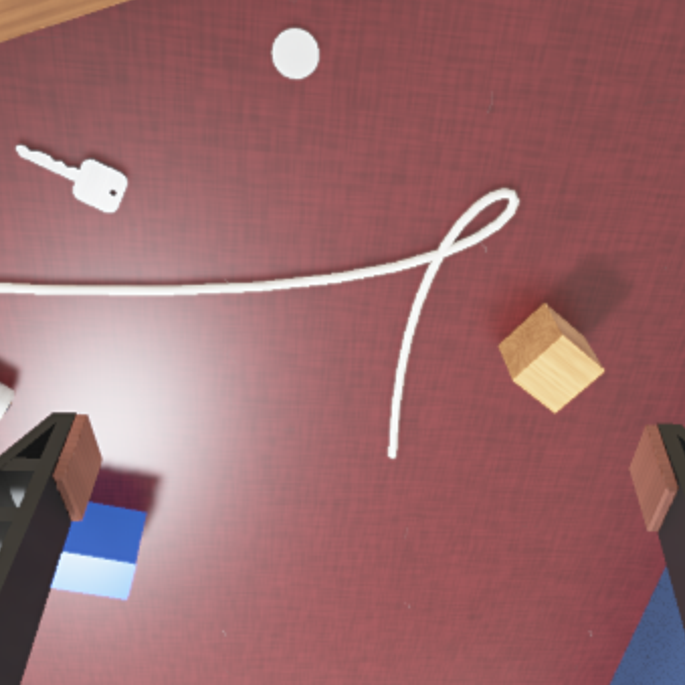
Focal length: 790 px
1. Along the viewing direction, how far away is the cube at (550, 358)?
about 44.3 cm
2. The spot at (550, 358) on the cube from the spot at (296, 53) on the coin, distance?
about 20.9 cm
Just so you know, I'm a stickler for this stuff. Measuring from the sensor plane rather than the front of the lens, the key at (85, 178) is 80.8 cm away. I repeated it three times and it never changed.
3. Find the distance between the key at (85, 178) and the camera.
80.8 cm
